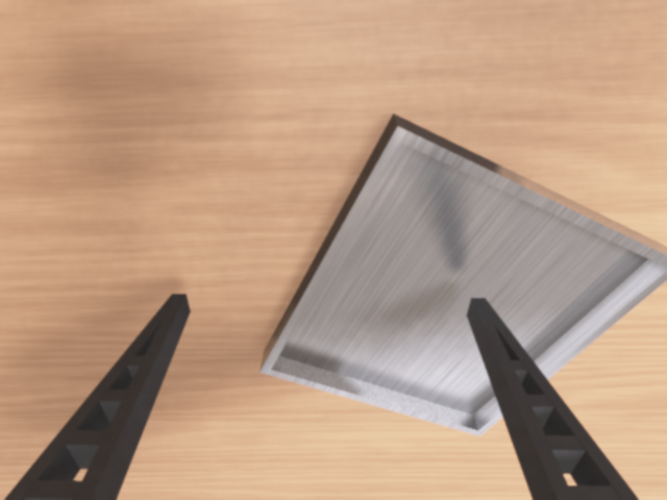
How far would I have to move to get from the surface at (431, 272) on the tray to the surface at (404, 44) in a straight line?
7.3 cm.

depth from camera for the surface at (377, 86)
11.2 cm.

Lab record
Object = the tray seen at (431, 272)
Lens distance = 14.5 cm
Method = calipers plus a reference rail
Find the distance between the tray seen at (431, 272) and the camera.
14.5 cm.

